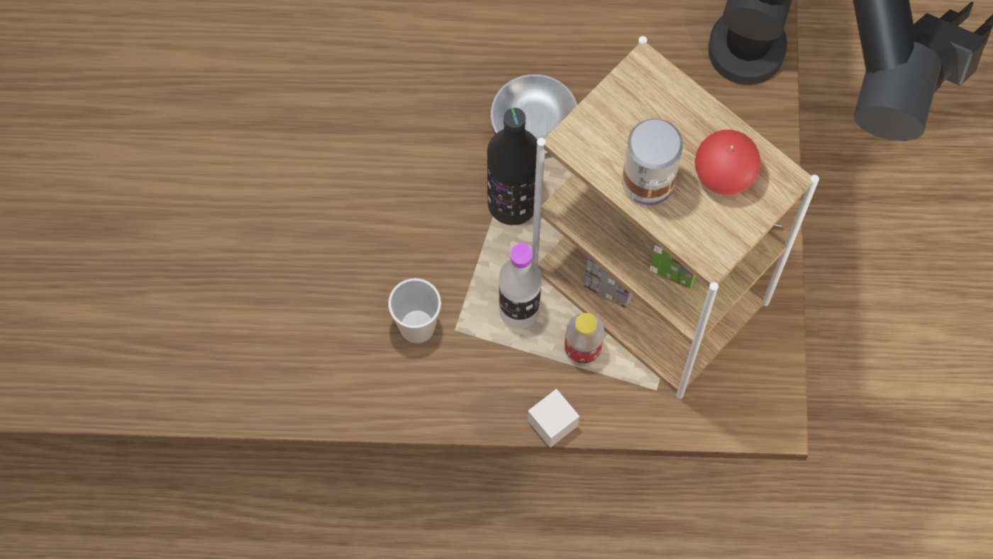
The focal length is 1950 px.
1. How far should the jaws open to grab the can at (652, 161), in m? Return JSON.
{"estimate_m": 0.06}
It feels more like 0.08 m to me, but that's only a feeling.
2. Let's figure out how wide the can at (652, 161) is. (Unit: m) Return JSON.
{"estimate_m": 0.06}
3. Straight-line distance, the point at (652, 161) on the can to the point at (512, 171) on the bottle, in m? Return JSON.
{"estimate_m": 0.45}
